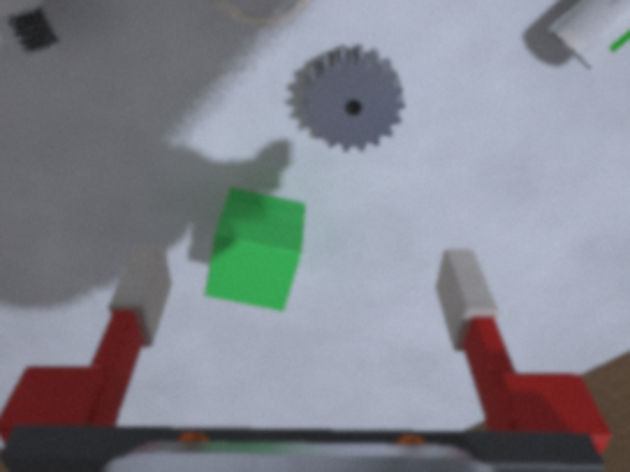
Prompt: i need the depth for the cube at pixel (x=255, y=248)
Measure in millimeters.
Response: 235 millimetres

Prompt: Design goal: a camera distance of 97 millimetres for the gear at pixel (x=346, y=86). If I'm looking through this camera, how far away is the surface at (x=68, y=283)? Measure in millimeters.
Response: 317 millimetres

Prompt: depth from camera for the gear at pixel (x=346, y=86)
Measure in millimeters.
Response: 203 millimetres

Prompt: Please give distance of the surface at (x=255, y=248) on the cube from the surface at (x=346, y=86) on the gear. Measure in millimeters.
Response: 89 millimetres

